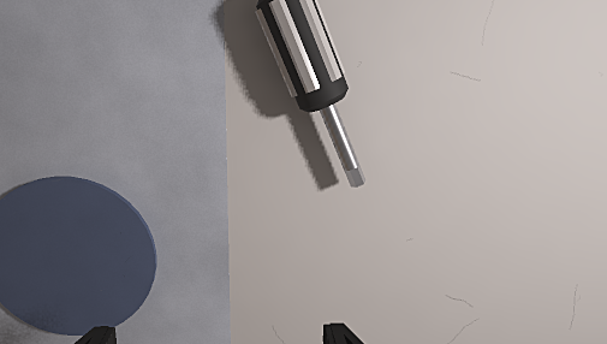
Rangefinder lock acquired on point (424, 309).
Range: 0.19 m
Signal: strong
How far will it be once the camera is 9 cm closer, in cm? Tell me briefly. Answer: That comes to 10 cm.
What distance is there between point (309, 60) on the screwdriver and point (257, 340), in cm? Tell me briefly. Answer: 11.9 cm
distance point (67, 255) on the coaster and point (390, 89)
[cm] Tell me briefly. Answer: Straight line: 13.8 cm.
